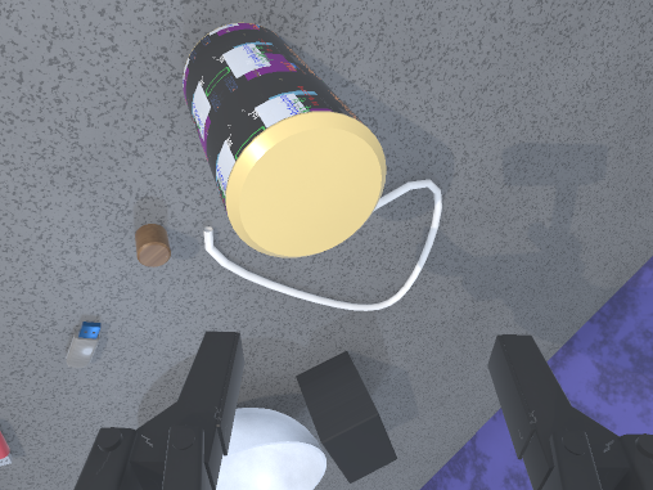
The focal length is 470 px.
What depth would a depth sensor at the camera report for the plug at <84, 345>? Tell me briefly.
The distance from the camera to the plug at <84, 345> is 33.5 cm.
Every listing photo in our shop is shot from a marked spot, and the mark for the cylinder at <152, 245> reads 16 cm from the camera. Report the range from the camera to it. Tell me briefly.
The z-distance from the camera to the cylinder at <152, 245> is 16 cm.
